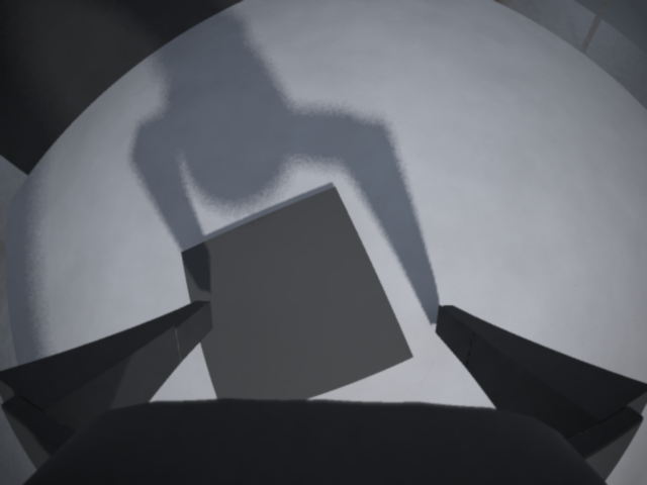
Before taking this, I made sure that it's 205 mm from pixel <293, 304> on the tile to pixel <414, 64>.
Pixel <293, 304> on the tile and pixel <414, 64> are 205 mm apart.
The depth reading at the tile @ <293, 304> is 135 mm.
